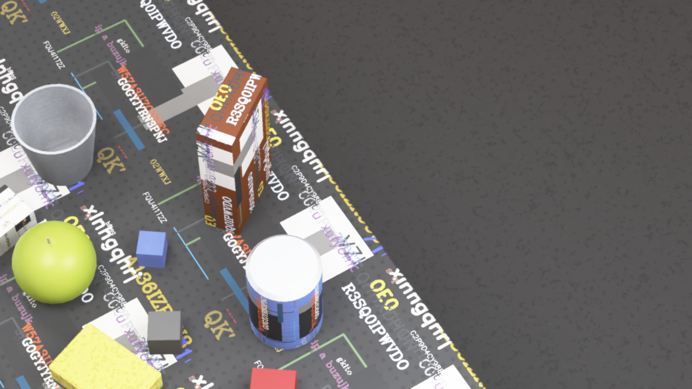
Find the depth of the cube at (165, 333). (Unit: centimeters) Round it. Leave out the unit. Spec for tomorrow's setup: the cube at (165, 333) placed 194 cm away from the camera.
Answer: 174
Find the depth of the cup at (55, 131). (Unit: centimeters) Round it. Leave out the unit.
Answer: 189
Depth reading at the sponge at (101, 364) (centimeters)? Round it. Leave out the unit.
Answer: 173
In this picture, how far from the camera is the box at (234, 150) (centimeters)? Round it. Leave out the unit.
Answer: 171
